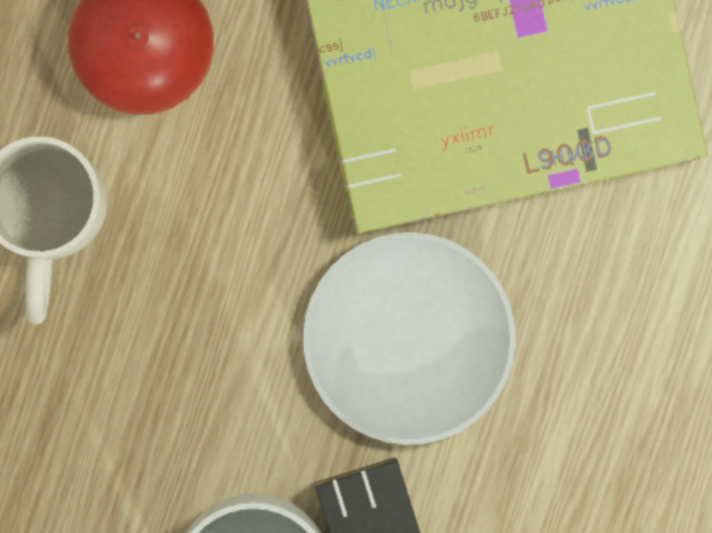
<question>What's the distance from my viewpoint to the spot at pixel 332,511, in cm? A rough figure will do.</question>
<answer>183</answer>
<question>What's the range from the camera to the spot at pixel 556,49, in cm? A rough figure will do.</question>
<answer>182</answer>
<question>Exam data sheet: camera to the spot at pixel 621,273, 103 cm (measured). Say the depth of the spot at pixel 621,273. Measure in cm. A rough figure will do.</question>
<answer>103</answer>
